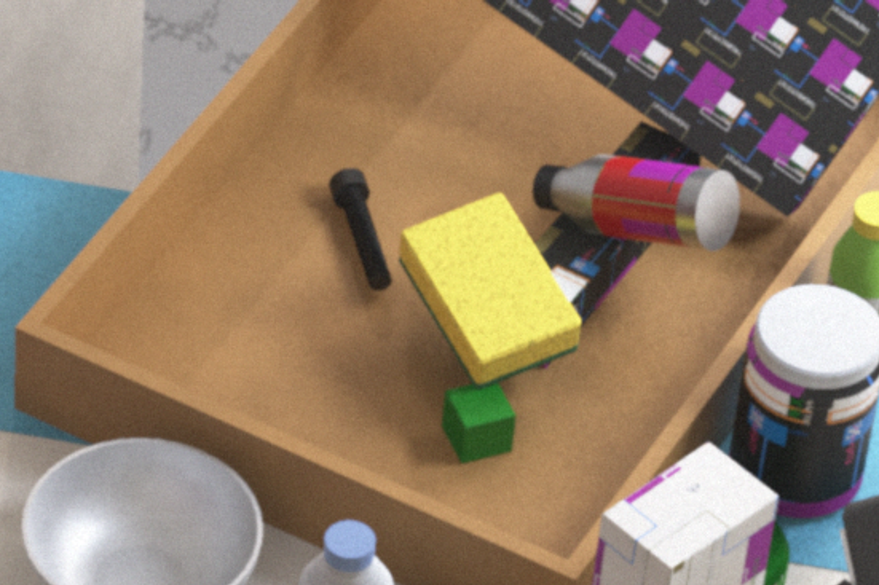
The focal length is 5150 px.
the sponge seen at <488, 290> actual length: 0.12 meters
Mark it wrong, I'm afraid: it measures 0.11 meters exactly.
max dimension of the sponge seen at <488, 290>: 0.11 meters
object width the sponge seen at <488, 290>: 0.07 meters
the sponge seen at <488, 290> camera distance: 3 meters
